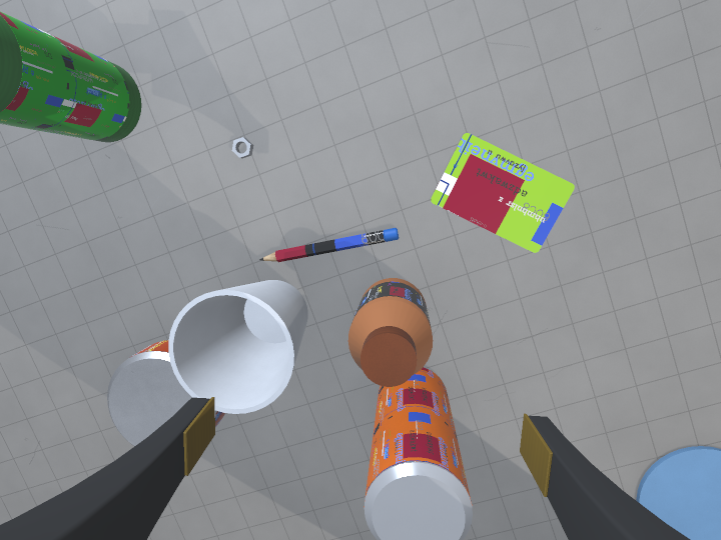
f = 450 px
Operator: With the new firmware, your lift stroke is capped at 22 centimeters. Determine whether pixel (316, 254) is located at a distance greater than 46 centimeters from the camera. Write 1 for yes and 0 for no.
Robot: 0
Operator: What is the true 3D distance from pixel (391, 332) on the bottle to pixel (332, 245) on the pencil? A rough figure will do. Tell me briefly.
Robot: Roughly 11 centimeters.
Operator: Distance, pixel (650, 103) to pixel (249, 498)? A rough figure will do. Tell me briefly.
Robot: Estimated: 43 centimeters.
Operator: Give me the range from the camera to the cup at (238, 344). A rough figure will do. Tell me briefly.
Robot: I'd estimate 33 centimeters.
